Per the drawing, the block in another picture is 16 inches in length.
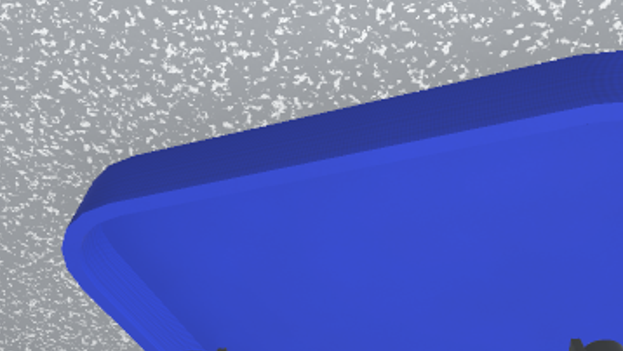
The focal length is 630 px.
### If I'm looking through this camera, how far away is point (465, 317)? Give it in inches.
About 7 inches from the camera.

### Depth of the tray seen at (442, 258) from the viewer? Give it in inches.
The tray seen at (442, 258) sits about 6 inches away.

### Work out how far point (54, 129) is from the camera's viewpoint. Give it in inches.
Looks like 6 inches.

